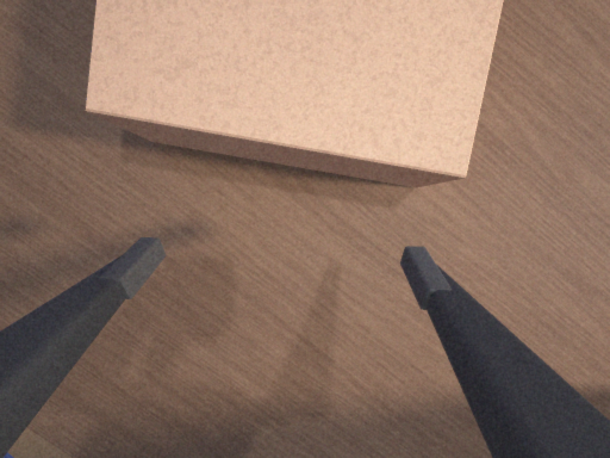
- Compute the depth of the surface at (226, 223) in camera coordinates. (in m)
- approx. 0.14 m
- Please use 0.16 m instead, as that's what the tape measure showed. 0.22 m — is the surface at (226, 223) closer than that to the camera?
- yes
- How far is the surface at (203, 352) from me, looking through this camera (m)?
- approx. 0.17 m
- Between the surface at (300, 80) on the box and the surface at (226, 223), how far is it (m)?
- approx. 0.1 m
